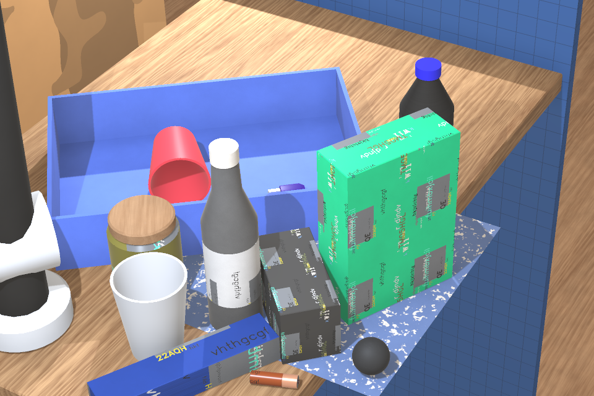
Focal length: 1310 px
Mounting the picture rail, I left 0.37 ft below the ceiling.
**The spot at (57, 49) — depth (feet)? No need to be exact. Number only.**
7

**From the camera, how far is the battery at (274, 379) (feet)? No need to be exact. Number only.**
4

